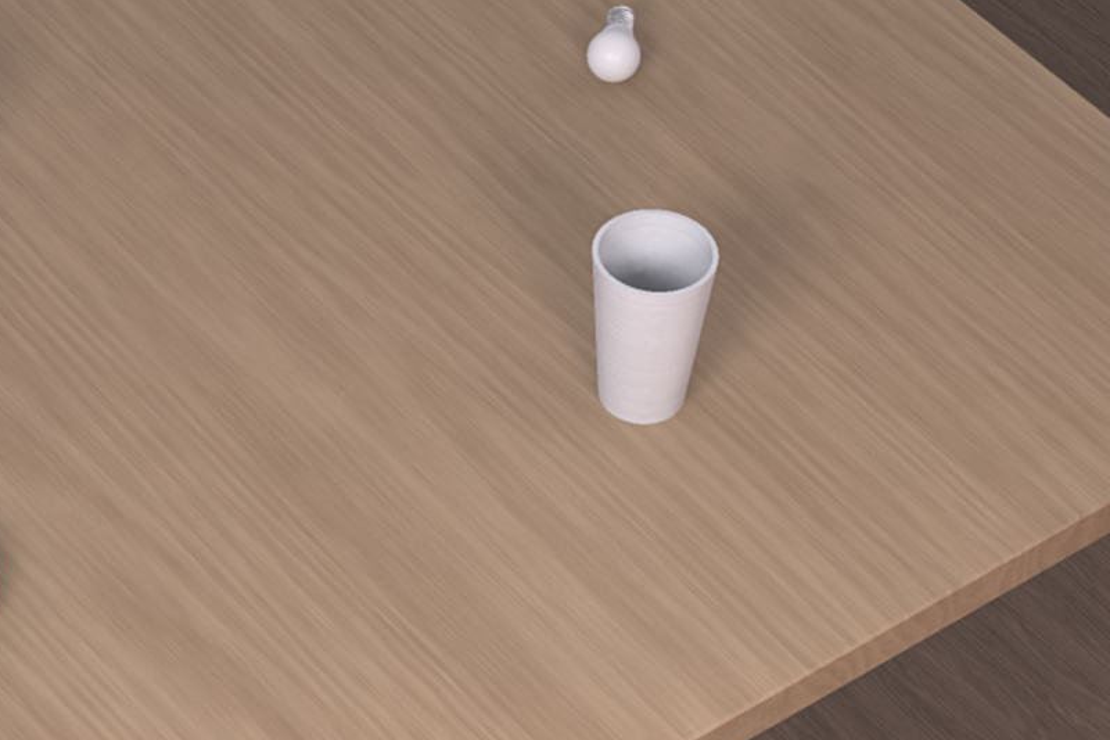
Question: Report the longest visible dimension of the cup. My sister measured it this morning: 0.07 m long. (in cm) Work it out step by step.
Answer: Actual span ~ 7.0 cm (as stated)
There's nothing to calculate: the length is 7.0 cm.
